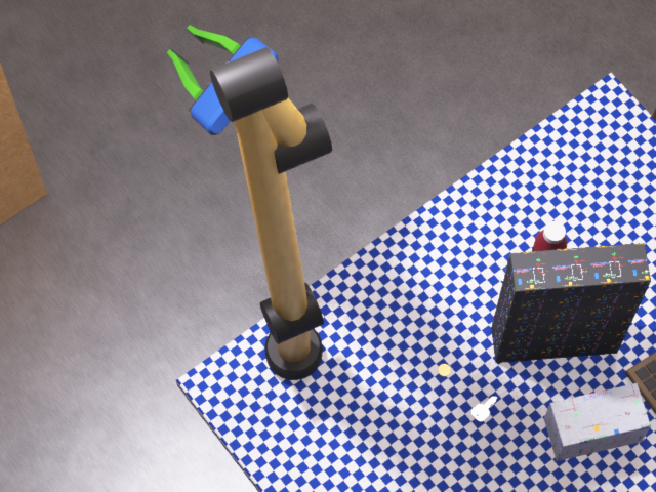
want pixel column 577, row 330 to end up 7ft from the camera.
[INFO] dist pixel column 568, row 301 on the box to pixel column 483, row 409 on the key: 1ft
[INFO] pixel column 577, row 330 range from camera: 8ft
